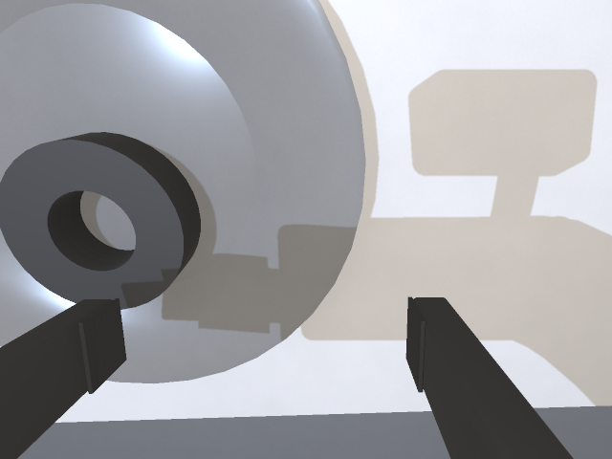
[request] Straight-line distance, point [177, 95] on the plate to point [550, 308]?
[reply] Around 18.4 centimetres
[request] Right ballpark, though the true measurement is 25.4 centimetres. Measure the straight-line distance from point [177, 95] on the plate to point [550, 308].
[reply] 25.4 centimetres
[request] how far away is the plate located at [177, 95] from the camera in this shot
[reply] Around 19.5 centimetres
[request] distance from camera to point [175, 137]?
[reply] Around 20.3 centimetres
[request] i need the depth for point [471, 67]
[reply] Around 18.3 centimetres
